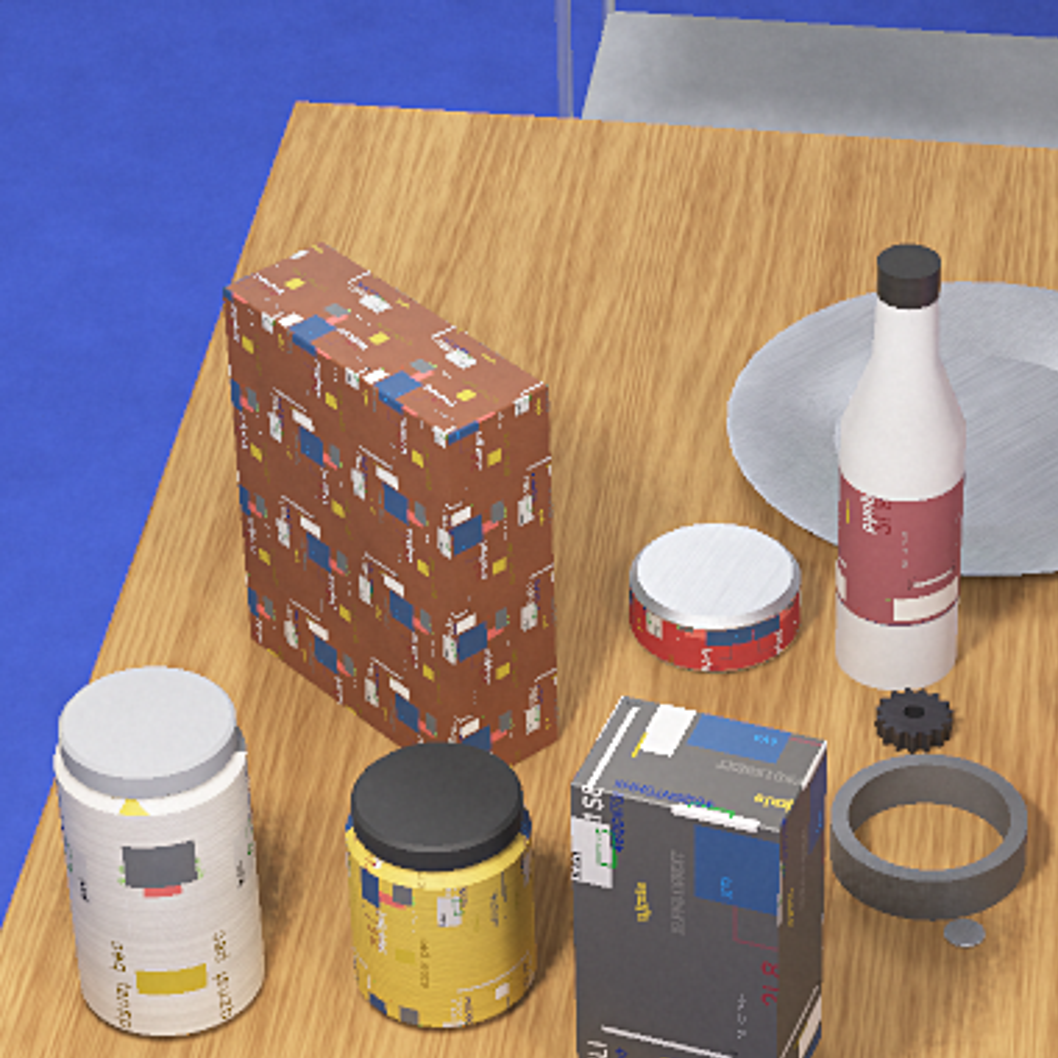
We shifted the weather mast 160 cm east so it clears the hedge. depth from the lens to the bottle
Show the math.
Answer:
Actual size ≈ 5.8 cm
Edge pixels: (842, 466), (964, 469)
Apparent size = √((964 − 842)² + (469 − 466)²) = 122 px
Focal length ≈ 4340 px
Depth = focal length × actual size / apparent size = 4340 × 5.8 / 122 = 206.3 cm
